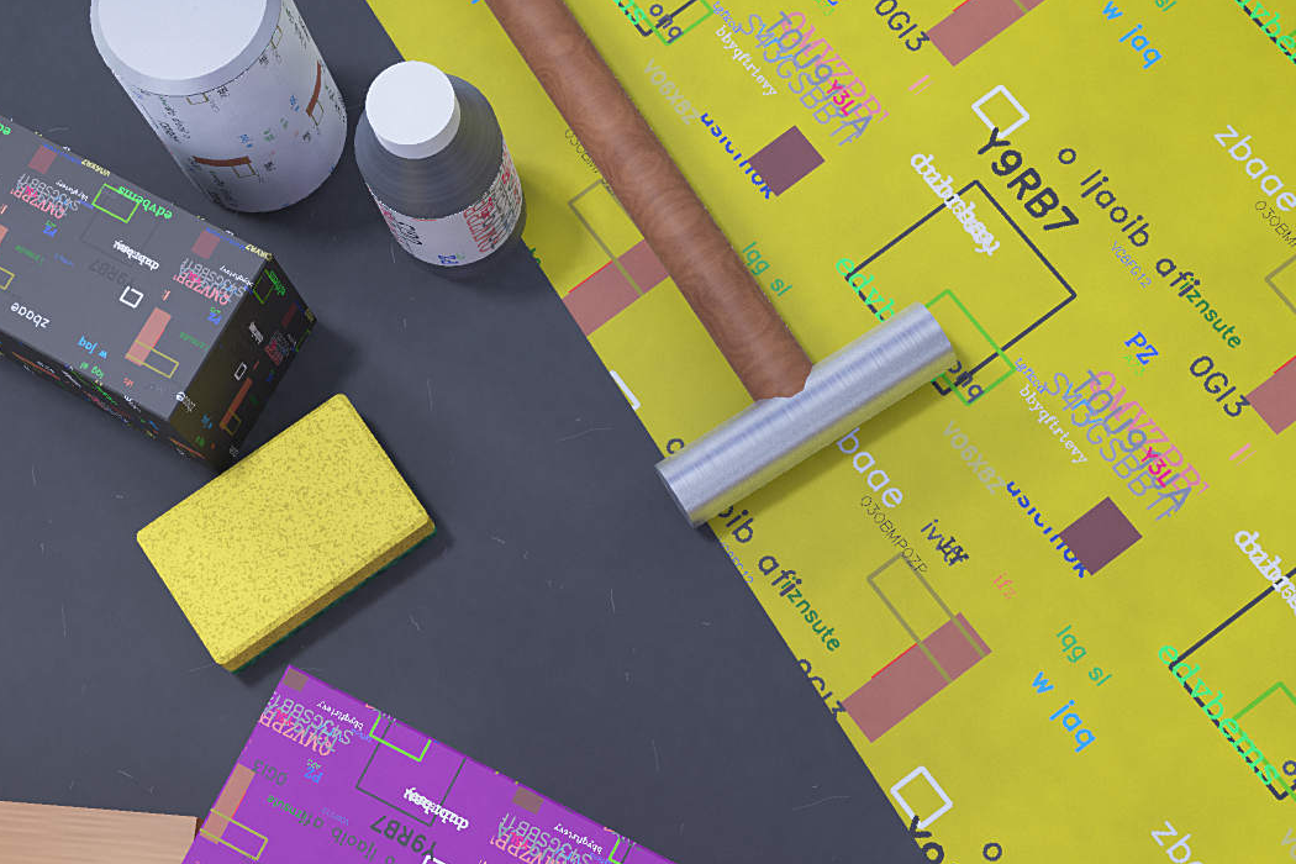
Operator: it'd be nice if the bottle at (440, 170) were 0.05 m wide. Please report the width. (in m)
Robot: 0.049 m
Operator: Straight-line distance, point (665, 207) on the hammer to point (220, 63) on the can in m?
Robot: 0.172 m
